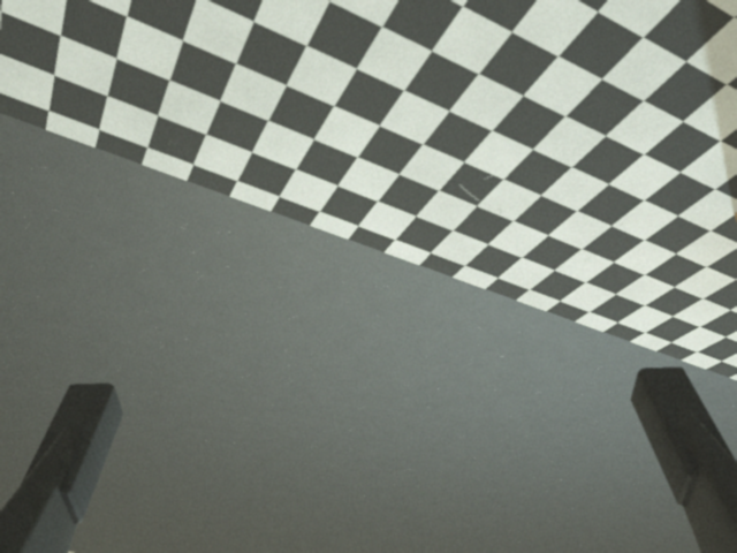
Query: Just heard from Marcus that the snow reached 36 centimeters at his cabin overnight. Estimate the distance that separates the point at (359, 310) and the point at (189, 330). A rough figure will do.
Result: 46 centimeters
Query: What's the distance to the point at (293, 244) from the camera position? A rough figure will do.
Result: 145 centimeters
